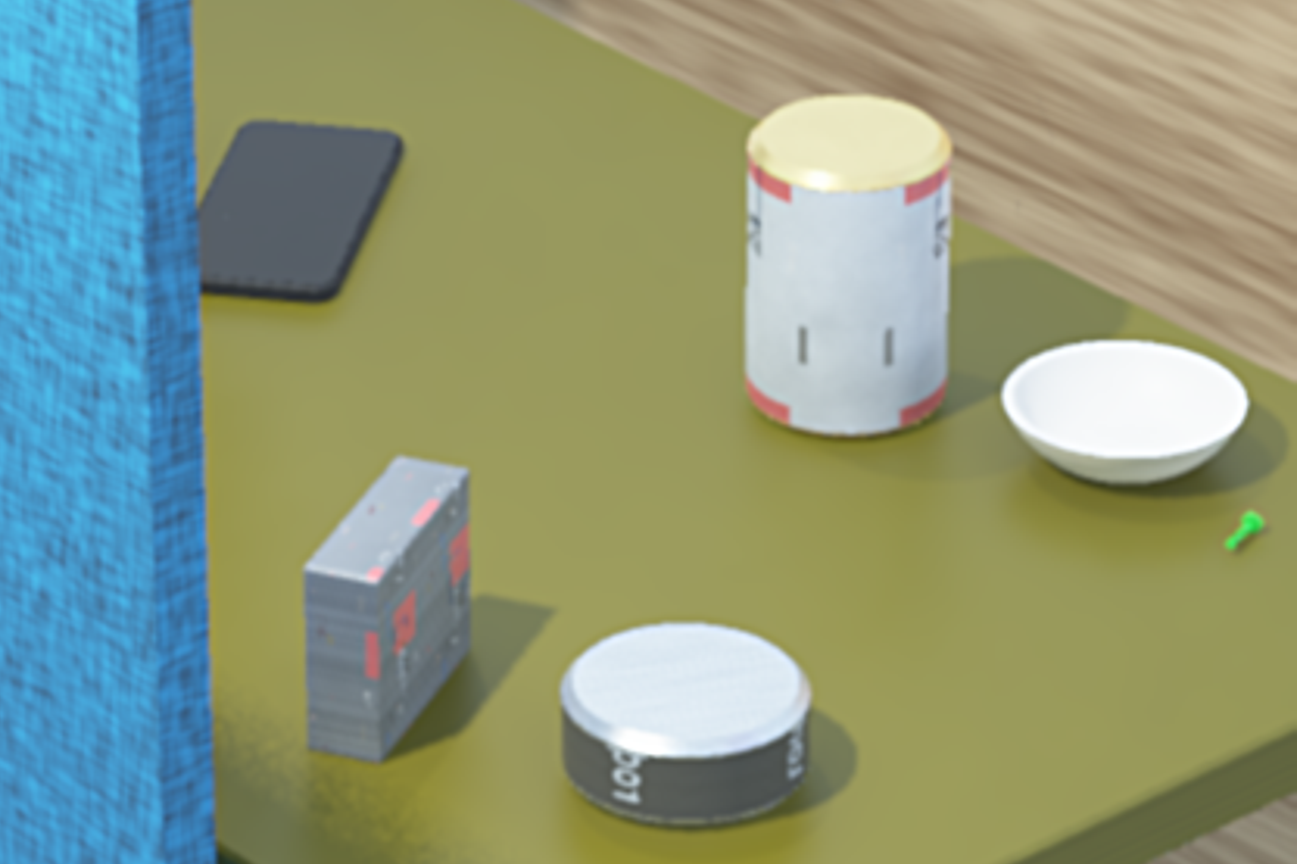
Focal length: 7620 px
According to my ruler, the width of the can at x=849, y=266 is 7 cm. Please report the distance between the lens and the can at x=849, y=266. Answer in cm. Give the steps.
True size ≈ 7.0 cm (from the question)
Edge pixels: (749, 268), (946, 268)
Size in pixels = 946 - 749 = 197 px
Depth = focal length · true size / size in pixels = 7620 · 7.0 / 197 = 270.8 cm
